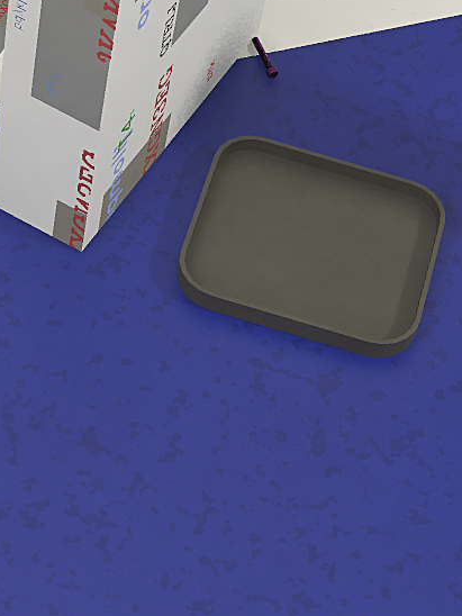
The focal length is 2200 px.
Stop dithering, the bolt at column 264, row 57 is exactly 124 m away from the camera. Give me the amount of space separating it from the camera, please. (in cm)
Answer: About 124 centimetres, going by the photo. Is 124 m a typo?
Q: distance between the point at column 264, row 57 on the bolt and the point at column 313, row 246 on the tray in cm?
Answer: Roughly 13 centimetres
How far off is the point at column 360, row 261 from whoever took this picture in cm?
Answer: Roughly 116 centimetres
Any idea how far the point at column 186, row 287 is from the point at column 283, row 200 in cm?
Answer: Roughly 8 centimetres
